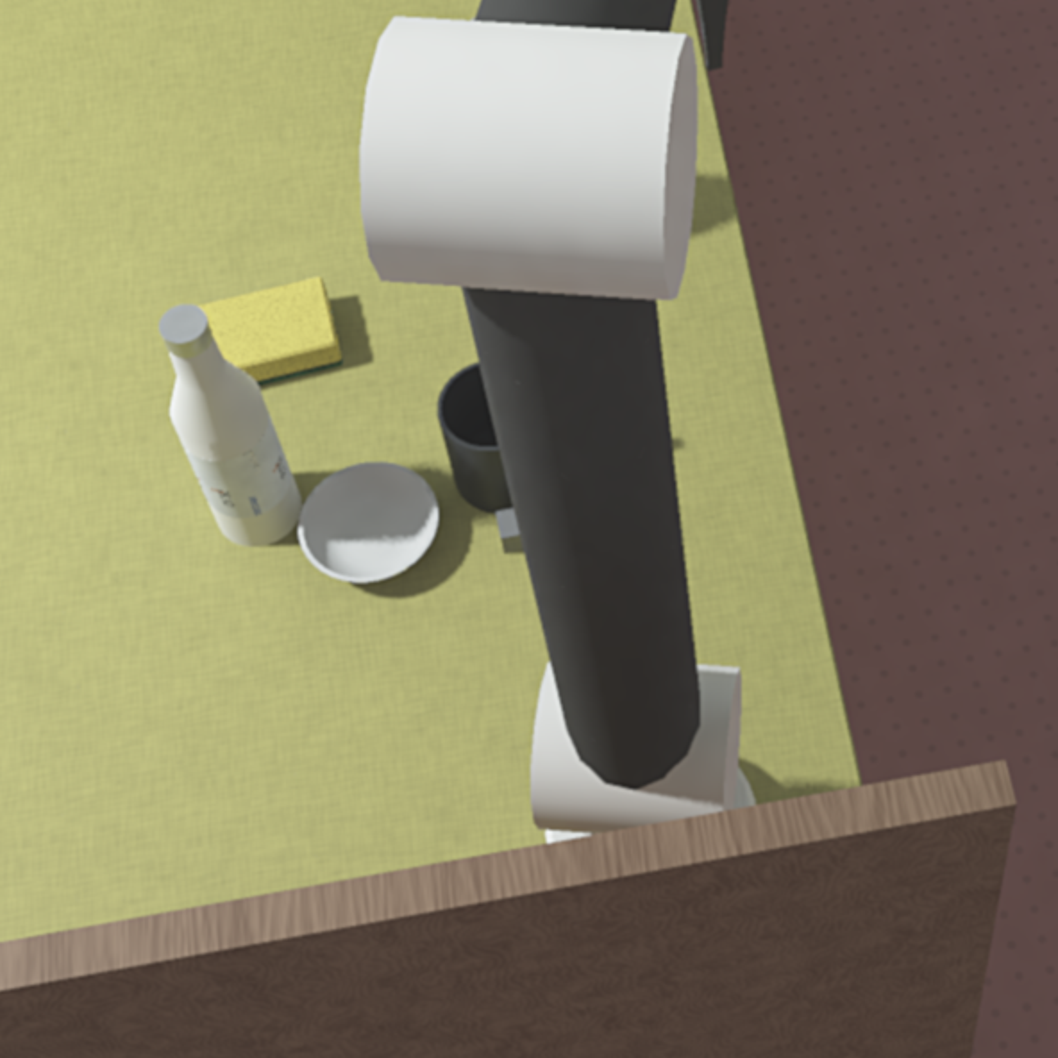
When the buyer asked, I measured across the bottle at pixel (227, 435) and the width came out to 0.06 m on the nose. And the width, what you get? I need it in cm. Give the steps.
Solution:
Physical size = 6.0 cm (given)
No estimate is needed, so the answer is 6.0 cm.
